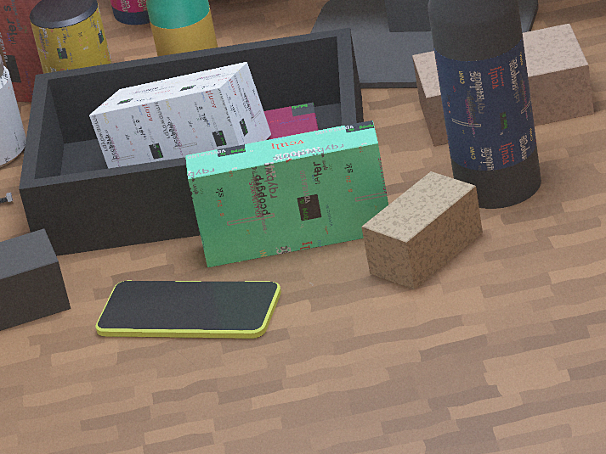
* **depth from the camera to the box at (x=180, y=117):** 2.2 metres
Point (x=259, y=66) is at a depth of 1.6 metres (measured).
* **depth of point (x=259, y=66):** 1.6 metres
